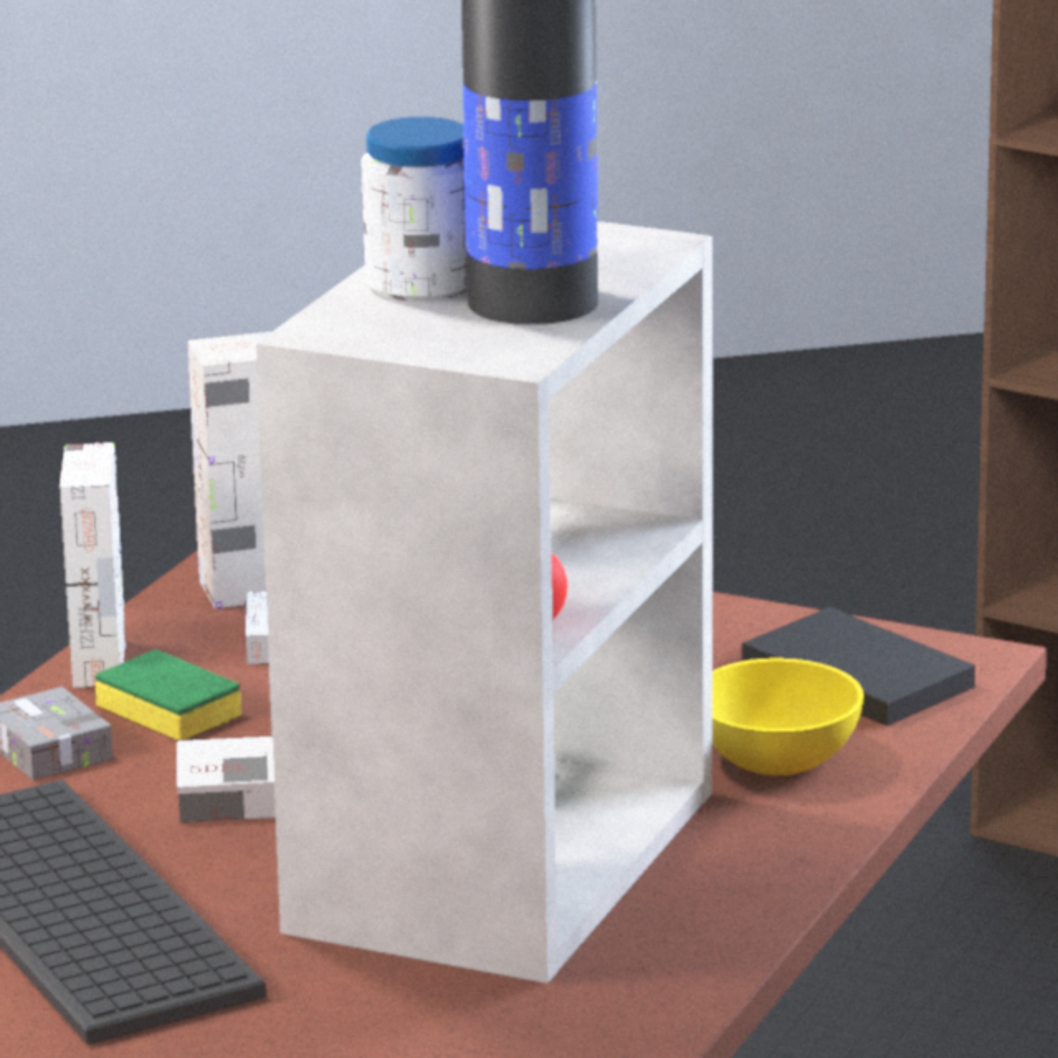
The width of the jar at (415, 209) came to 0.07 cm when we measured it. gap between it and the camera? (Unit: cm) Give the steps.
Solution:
0.07 cm can't be right, so I'll go by the picture.
Real size ≈ 6.8 cm
Edges: (365, 209), (466, 207)
Size in the image = √((466 - 365)² + (209 - 207)²) = 101 px
Focal length ≈ 4310 px
Depth = focal length · real size / size in the image = 4310 · 6.8 / 101 = 290.2 cm
